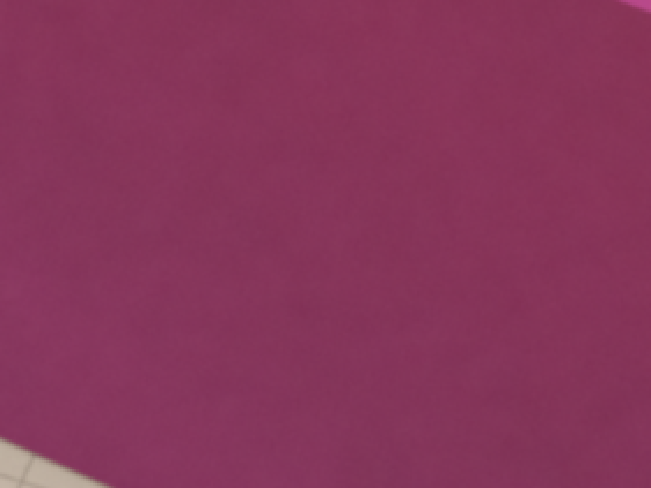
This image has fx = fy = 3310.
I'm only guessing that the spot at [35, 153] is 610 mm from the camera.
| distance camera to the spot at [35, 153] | 665 mm |
